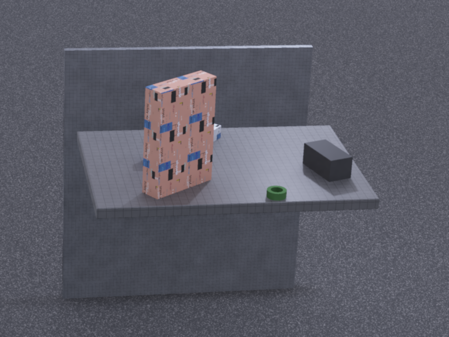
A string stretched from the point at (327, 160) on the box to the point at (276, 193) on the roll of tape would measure 20 centimetres.
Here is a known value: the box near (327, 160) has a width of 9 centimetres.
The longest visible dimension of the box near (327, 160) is 15 centimetres.
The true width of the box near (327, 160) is 9 centimetres.
